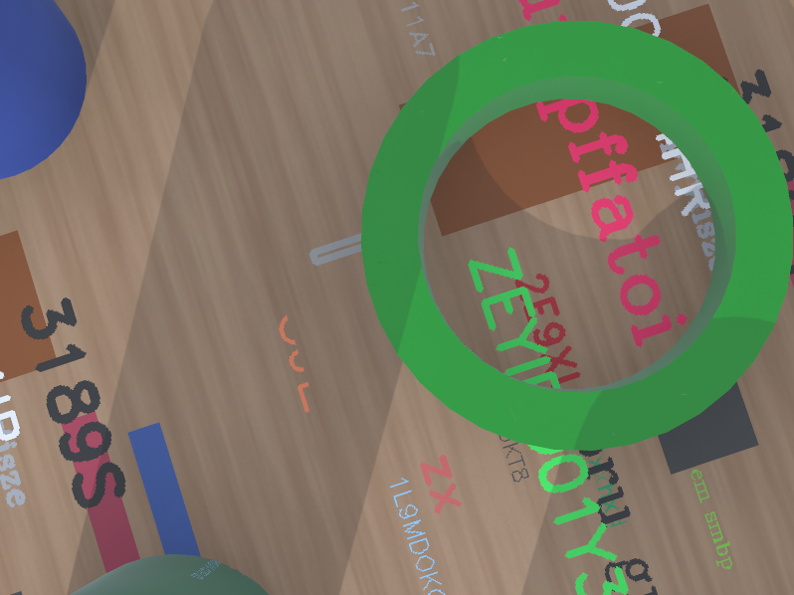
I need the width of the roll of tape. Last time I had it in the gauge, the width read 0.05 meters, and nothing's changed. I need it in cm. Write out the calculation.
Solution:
Real size = 5.0 cm (your figure)
Answer: 5.0 cm
